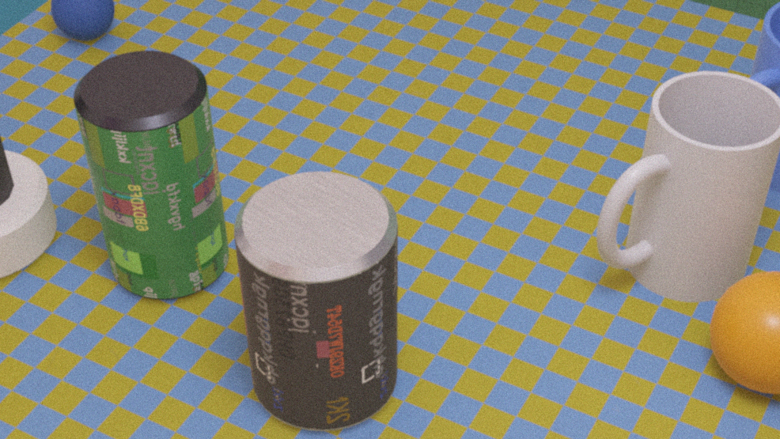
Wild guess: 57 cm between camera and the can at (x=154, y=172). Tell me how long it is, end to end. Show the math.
Depth: about 64.5 cm
Endpoints: (132, 51), (181, 296)
Size in pixels = sqrt((181 - 132)^2 + (296 - 51)^2) = 250 px
Focal length: about 1230 px
True size = depth * size in pixels / focal length = 64.5 * 250 / 1230 = 13.1 cm
